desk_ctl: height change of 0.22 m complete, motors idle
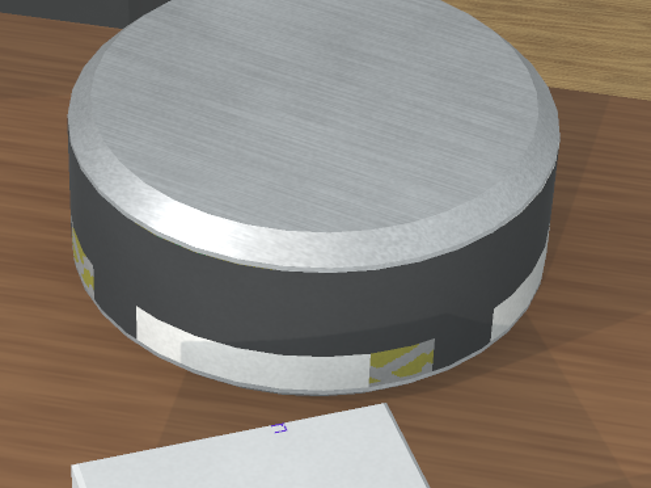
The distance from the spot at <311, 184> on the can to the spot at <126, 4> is 1.303 m.
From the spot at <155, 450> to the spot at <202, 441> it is 0.007 m.
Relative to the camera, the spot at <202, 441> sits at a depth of 0.334 m.
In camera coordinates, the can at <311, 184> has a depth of 0.387 m.
